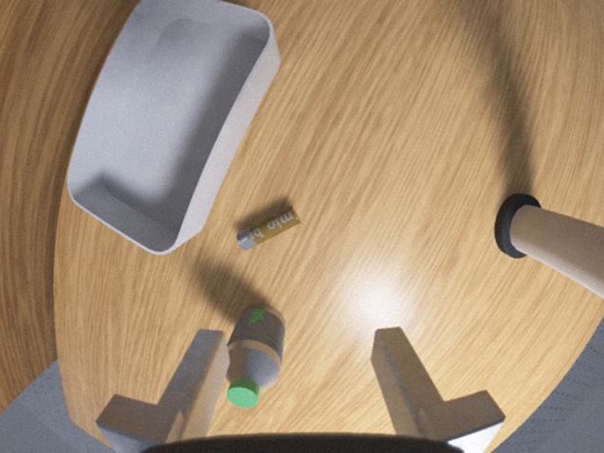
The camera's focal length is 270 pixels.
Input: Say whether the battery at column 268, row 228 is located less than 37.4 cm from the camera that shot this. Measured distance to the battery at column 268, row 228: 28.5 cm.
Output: yep
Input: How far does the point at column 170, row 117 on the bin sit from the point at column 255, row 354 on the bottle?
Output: about 27.6 cm
